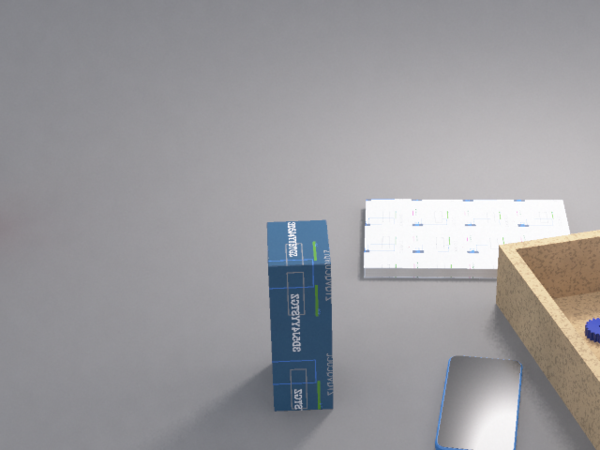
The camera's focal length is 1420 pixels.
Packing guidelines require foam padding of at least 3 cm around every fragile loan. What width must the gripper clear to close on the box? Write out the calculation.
Distance from the camera ≈ 136.5 cm
Opposite edges: (270, 316), (331, 314)
Size in pixels = √((331 − 270)² + (316 − 314)²) = 61 px
True size = distance from the camera × size in pixels / focal length = 136.5 × 61 / 1420 = 5.9 cm
